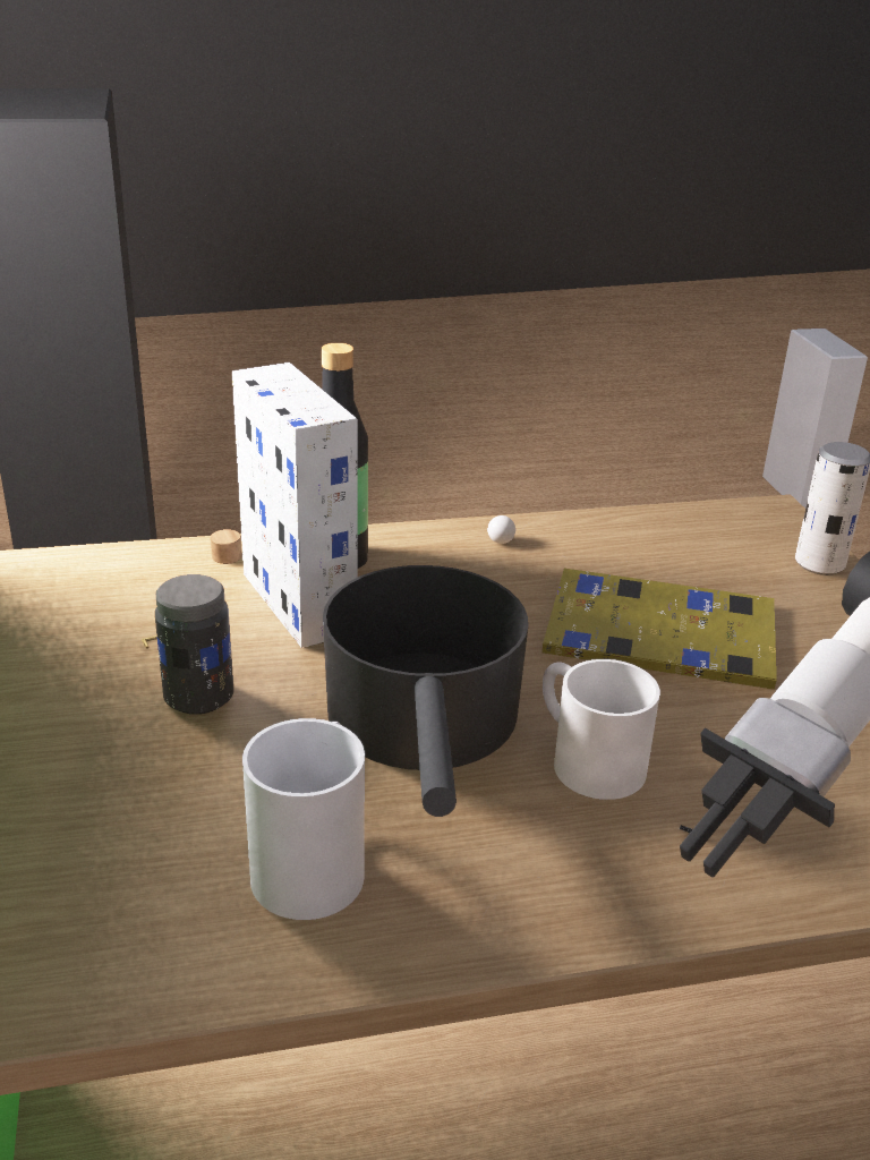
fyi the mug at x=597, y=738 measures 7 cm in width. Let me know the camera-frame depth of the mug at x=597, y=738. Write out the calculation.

True size = 7.0 cm (your figure)
Opposite edges: (557, 729), (653, 729)
Size in the image = 653 - 557 = 96 px
Focal length ≈ 1160 px
Distance from the camera = focal length * true size / size in the image = 1160 * 7.0 / 96 = 84.6 cm
